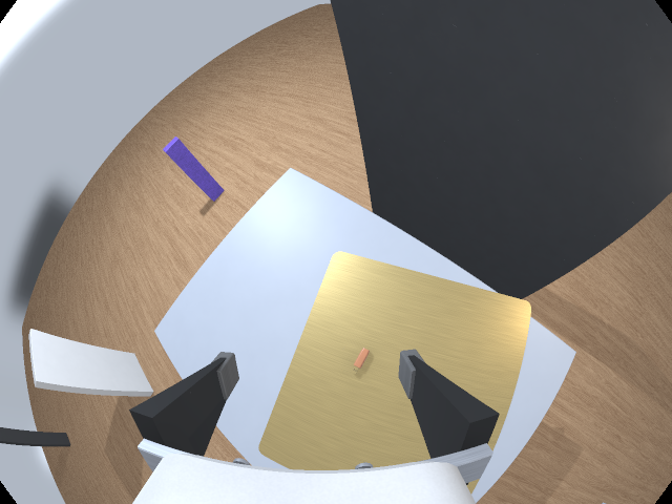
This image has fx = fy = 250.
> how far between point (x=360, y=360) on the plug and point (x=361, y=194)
39.3 inches
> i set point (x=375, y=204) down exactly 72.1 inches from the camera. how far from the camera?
72.1 inches
